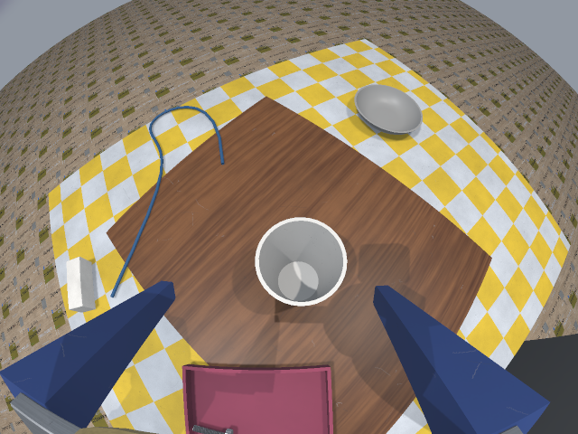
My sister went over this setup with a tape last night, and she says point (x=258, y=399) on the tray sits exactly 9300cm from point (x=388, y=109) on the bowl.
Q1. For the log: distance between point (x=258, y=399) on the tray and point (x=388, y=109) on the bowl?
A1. It looks closer to 44.6cm, so I'd double-check that 9300cm.

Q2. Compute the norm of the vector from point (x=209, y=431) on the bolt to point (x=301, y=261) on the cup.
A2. 21.3cm.

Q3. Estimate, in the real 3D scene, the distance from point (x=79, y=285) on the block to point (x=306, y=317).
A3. 28cm.

